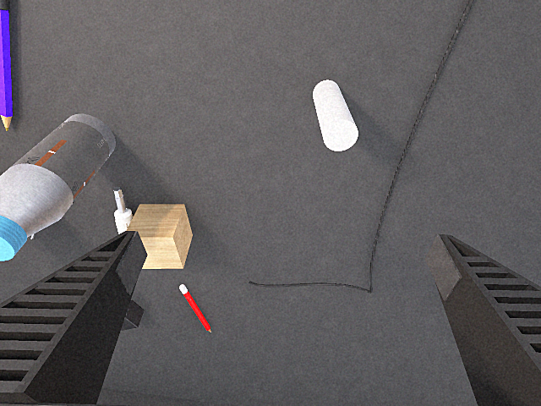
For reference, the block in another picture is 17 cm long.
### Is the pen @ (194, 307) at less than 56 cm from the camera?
Yes

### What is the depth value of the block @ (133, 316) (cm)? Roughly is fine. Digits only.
47

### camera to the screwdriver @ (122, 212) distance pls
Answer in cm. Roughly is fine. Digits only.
34

